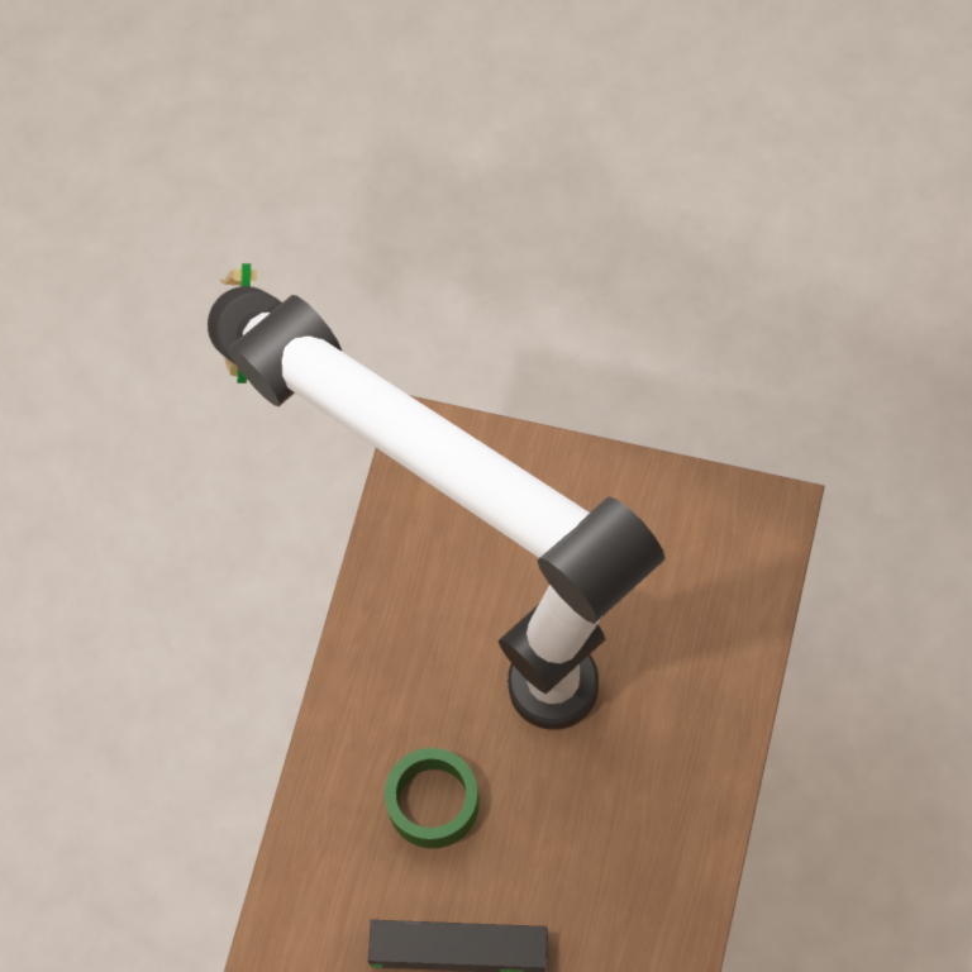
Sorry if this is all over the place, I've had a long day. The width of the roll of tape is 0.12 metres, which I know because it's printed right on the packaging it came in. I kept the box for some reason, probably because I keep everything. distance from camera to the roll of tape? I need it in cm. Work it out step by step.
True span ≈ 12.0 cm (given)
Edges: (386, 807), (477, 789)
Span in the image = √((477 - 386)² + (807 - 789)²) = 93 px
Focal length ≈ 2310 px
Depth = focal length × true span / span in the image = 2310 × 12.0 / 93 = 298.1 cm
